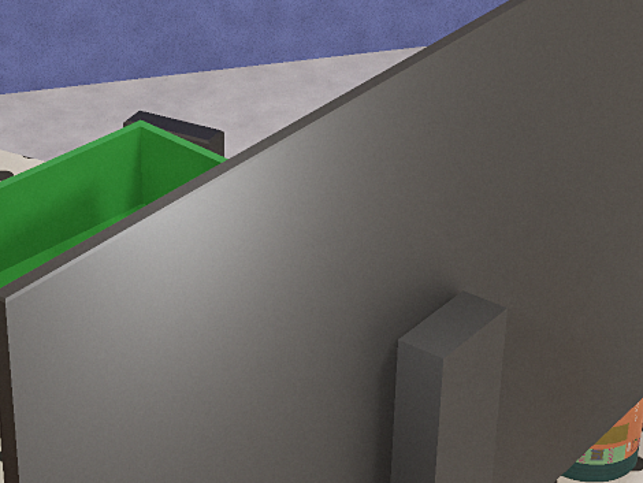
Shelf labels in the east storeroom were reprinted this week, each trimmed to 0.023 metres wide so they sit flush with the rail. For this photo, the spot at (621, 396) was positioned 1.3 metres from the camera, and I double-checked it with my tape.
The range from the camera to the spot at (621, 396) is 1.3 metres.
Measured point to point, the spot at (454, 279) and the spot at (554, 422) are 0.23 metres apart.
